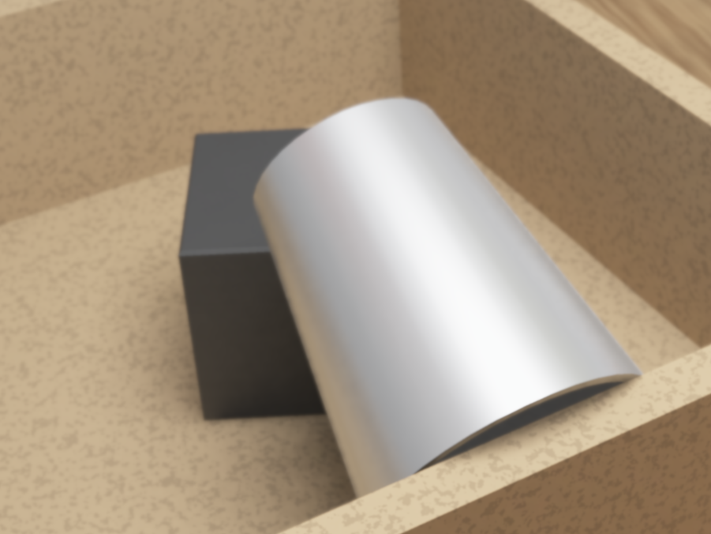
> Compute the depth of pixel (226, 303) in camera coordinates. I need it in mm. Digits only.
386
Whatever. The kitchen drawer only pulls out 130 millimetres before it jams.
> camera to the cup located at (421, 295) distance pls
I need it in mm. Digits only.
304
